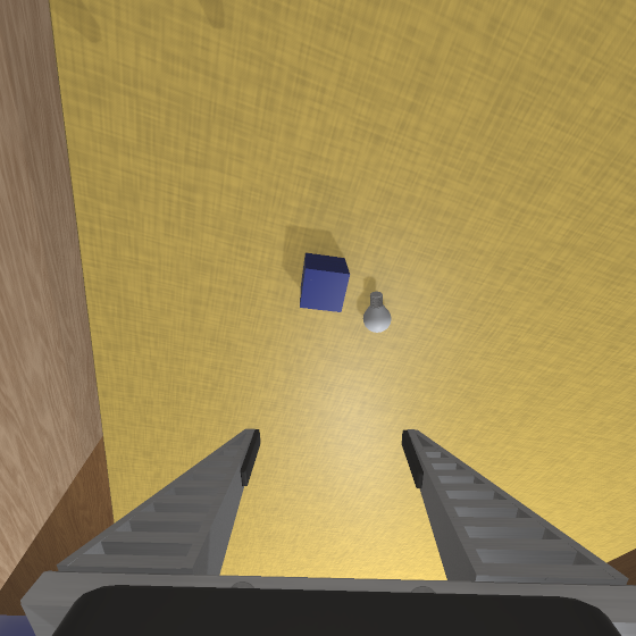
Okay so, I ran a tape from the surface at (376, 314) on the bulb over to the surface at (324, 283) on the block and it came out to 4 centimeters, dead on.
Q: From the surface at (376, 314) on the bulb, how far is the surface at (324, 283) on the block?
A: 4 centimeters
